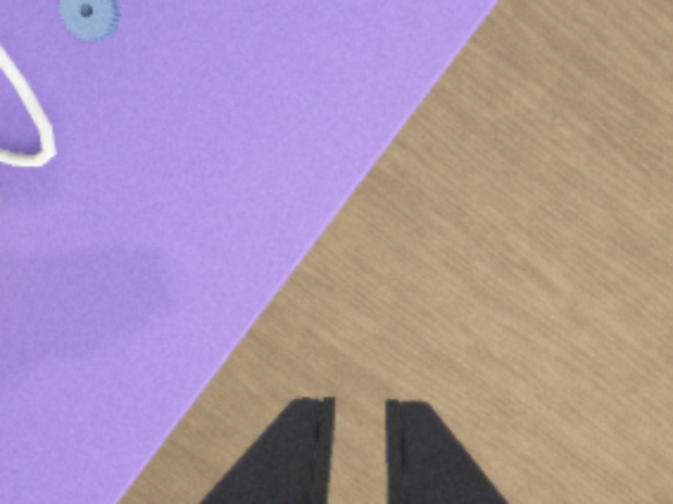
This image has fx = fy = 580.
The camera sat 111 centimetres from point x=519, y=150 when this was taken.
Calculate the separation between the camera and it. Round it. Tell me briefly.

Based on your figure, 111 centimetres.

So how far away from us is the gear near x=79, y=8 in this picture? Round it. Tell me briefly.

It's 28 centimetres away.

